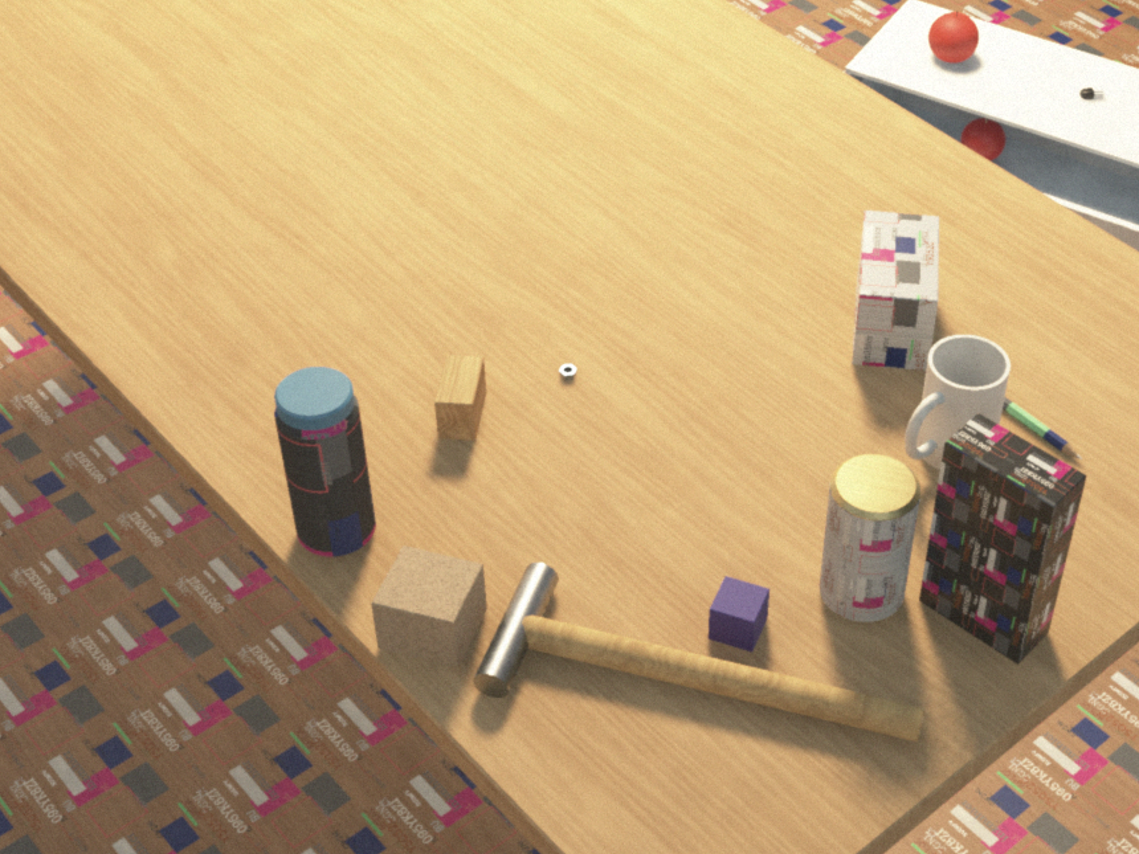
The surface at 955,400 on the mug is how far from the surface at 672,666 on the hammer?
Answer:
Approximately 0.32 meters.
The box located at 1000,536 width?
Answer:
Approximately 0.1 meters.
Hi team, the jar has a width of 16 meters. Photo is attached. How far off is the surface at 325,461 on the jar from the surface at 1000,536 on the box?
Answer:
Approximately 0.49 meters.
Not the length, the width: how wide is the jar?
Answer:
It looks closer to 0.06 meters, so I'd double-check that 16 meters.
